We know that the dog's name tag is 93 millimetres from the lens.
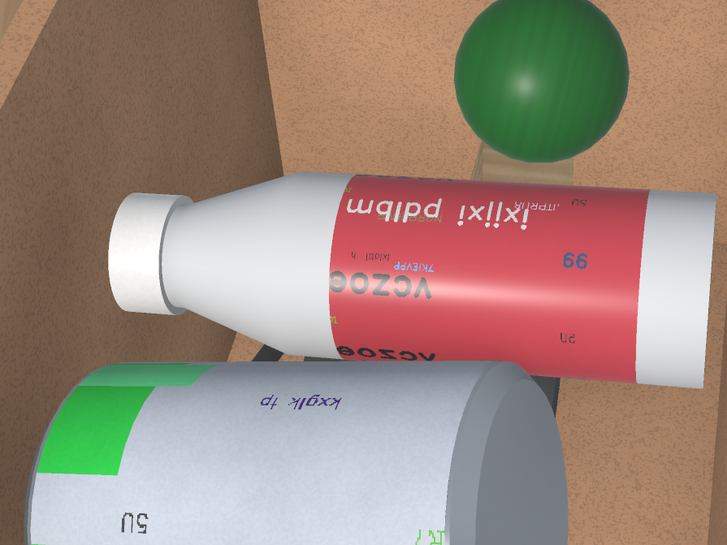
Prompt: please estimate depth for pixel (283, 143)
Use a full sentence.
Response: The distance between the lens and pixel (283, 143) is 581 millimetres.

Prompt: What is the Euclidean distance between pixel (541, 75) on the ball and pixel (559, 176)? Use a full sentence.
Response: In the real scene, pixel (541, 75) on the ball and pixel (559, 176) are separated by 53 millimetres, point to point.

